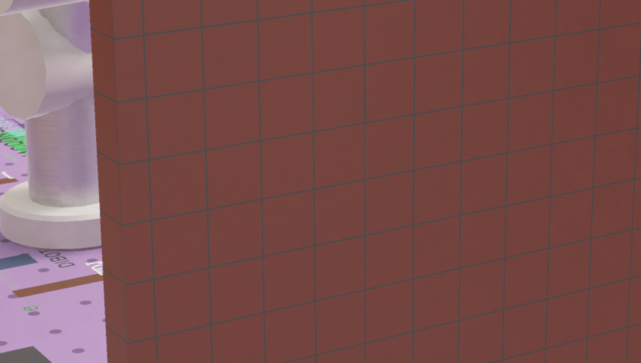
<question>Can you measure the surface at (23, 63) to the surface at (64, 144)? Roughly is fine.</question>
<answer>approx 9 cm</answer>
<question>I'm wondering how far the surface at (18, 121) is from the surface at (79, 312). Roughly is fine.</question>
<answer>I get 63 cm.</answer>
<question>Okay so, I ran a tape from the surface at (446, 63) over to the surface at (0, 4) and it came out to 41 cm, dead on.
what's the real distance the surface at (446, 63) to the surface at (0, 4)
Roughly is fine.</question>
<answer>Using the given value, 41 cm.</answer>
